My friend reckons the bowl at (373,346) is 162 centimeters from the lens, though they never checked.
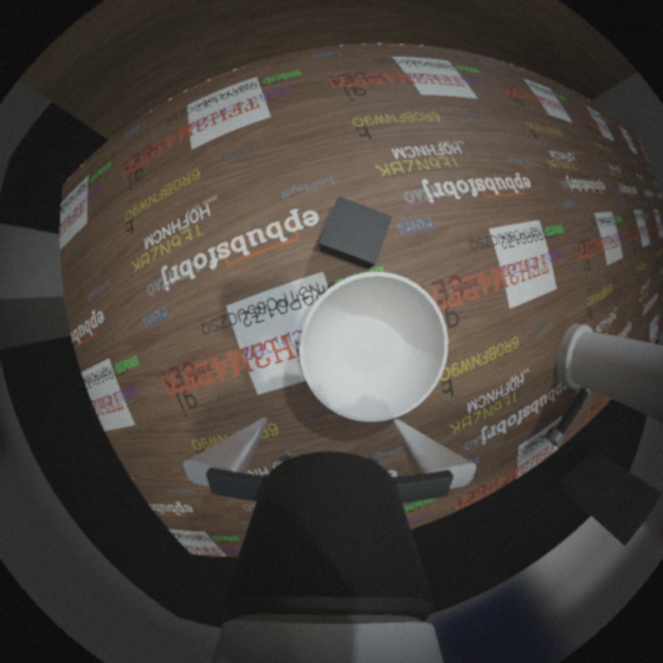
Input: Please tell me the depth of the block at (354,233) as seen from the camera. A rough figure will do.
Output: 18 centimeters
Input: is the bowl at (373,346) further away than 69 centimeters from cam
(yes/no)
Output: No
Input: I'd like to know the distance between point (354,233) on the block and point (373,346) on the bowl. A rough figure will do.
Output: 10 centimeters
